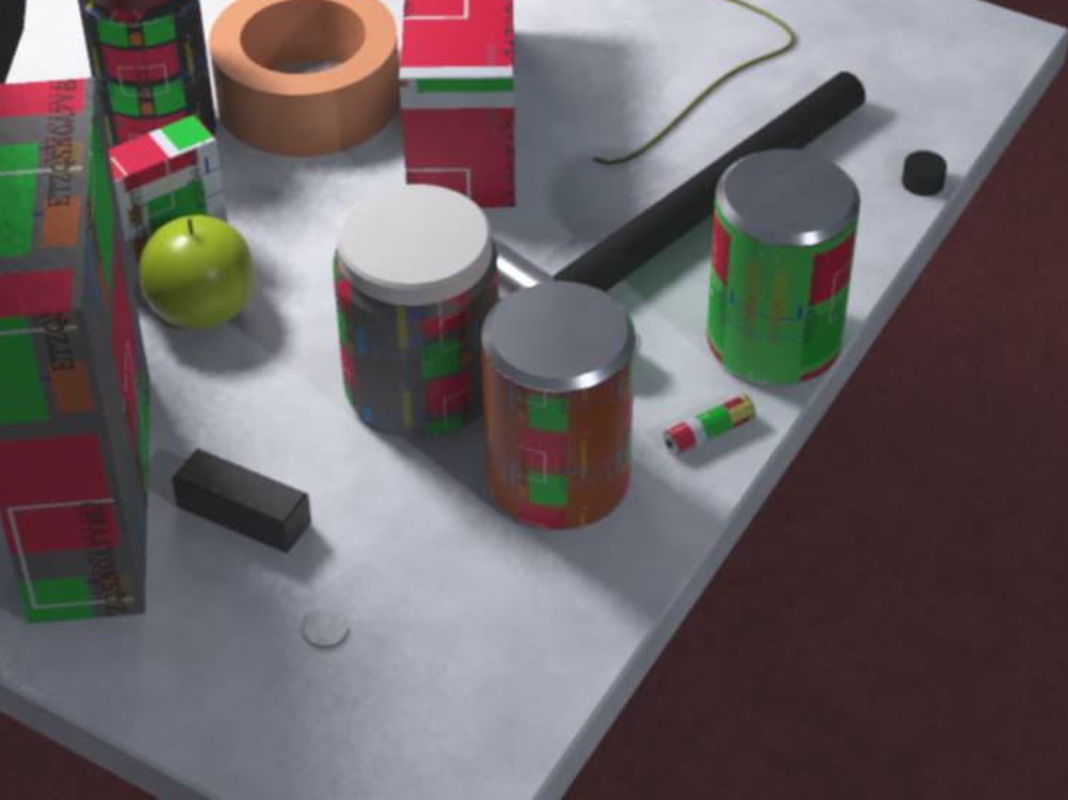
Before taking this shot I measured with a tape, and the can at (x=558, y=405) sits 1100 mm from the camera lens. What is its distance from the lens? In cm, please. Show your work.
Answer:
Depth = 110.0 cm (as stated)
So the depth is 110.0 cm.
